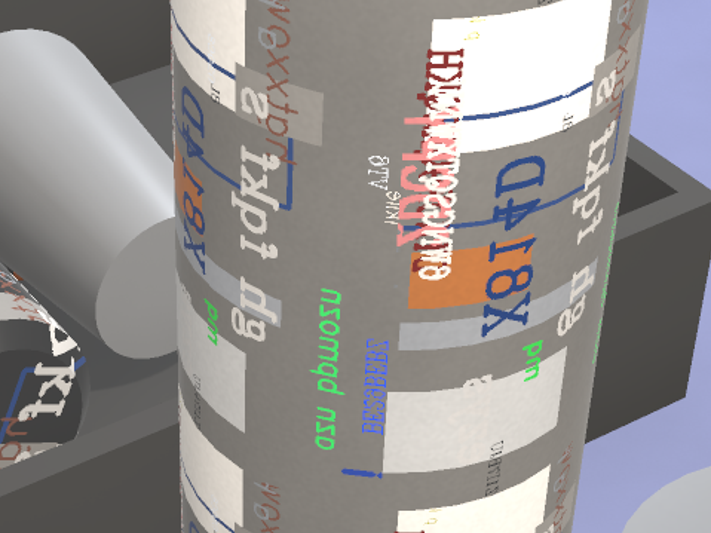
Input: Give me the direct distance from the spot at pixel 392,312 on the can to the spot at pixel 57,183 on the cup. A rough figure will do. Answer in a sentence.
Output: Measured in 3D, the distance from the spot at pixel 392,312 on the can to the spot at pixel 57,183 on the cup is 16 in.
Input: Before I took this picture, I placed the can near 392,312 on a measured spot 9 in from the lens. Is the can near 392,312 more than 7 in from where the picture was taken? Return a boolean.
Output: True
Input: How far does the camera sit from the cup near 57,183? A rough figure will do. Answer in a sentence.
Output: Seen from the camera, the cup near 57,183 lies at a depth of 24 in.
